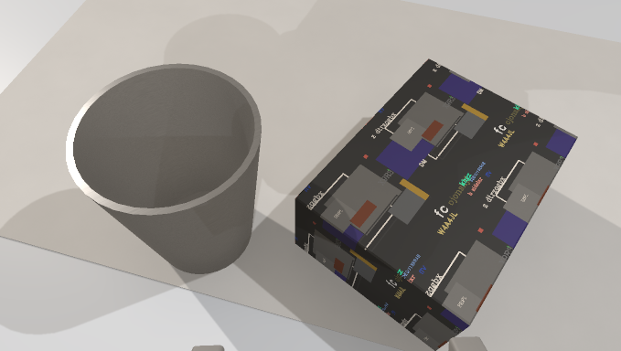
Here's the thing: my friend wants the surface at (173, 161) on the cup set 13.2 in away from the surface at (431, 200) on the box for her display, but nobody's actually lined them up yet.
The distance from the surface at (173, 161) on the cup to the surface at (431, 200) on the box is 5.9 in.
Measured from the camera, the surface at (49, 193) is 11.4 in away.
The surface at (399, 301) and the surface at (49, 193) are 9.3 in apart.
